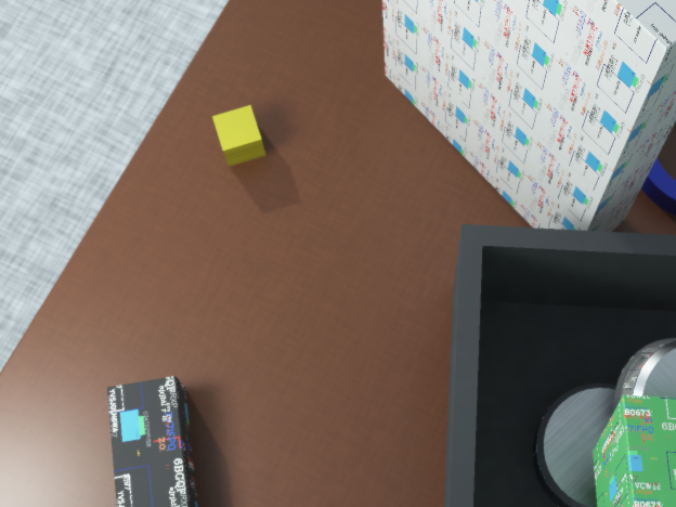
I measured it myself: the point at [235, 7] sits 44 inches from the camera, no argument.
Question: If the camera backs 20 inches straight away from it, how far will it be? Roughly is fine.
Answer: 64 inches

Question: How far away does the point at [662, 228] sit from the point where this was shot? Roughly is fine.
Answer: 40 inches

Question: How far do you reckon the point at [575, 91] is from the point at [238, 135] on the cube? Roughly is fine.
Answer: 14 inches

